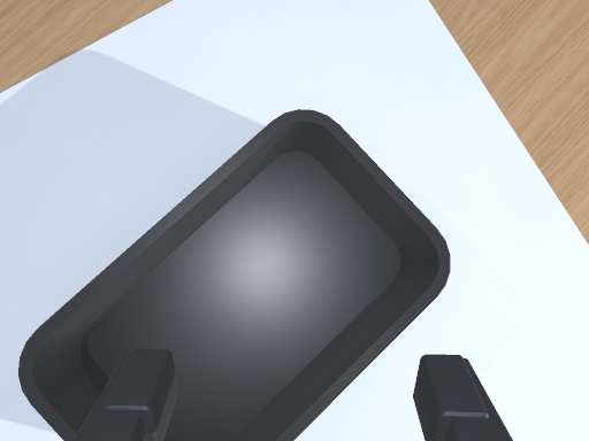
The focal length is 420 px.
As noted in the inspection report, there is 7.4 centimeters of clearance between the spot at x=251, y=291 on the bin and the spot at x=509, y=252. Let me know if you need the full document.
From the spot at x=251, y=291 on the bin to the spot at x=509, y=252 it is 7.4 centimeters.
